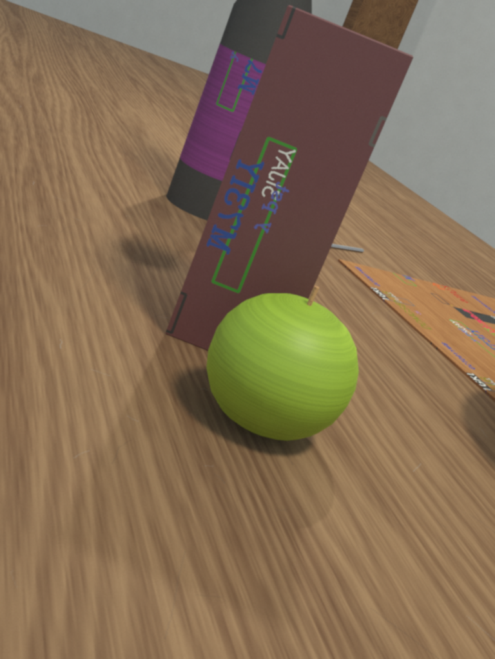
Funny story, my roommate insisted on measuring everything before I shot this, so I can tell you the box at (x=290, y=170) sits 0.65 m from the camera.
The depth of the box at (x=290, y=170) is 0.65 m.
